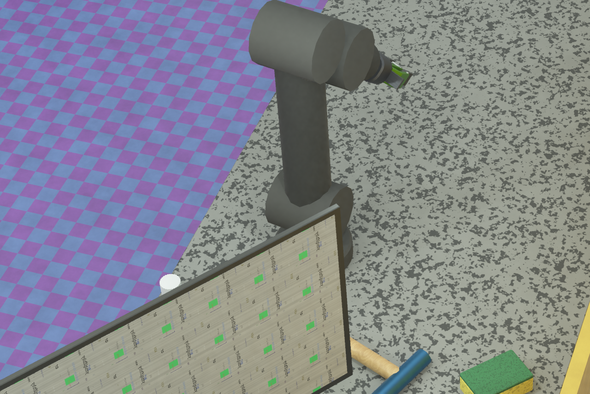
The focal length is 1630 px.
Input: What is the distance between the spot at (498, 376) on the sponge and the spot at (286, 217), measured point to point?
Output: About 0.4 m.
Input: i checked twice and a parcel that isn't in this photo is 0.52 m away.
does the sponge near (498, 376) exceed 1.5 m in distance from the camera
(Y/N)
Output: Y.
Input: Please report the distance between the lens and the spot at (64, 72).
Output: About 4.1 m.
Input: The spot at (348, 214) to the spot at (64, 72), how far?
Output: About 1.7 m.
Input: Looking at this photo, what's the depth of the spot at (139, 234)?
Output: About 3.6 m.
